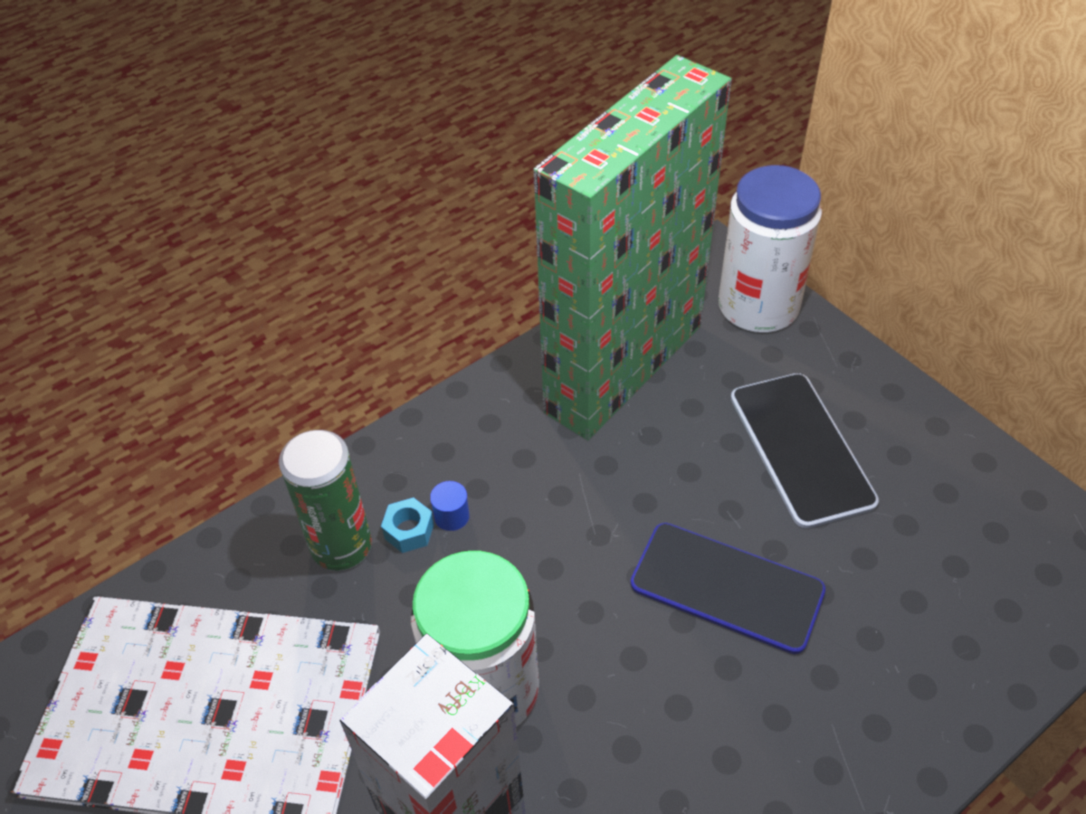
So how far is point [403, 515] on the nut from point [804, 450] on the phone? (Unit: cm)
36.3 centimeters

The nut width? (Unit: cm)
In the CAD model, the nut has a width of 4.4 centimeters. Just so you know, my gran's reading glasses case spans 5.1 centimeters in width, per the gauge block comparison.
4.4 centimeters

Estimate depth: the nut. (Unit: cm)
97.3 centimeters

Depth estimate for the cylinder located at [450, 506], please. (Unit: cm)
95.2 centimeters

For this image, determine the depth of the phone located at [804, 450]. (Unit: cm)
100.8 centimeters

